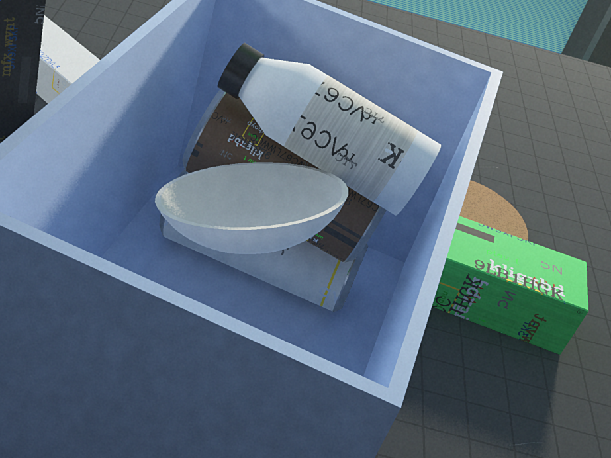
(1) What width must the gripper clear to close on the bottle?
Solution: 46 mm
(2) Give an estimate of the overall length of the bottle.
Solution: 124 mm
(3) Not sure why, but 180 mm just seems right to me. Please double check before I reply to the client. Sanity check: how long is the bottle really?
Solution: 124 mm
